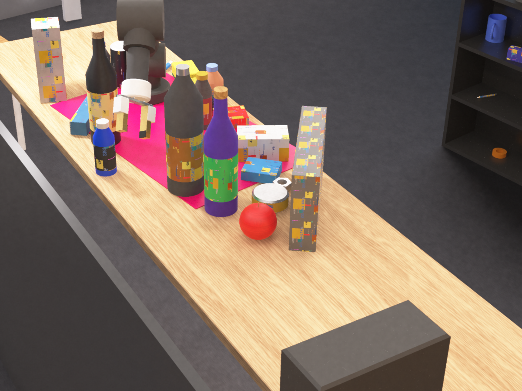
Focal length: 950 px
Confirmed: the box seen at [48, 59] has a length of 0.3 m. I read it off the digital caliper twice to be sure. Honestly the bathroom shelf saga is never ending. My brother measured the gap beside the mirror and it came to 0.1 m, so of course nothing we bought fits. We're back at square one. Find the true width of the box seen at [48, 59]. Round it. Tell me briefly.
0.1 m wide.
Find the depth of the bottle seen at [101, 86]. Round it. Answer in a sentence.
That's 3 m.
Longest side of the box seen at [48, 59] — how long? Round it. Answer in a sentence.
It's 0.3 m, as stated.
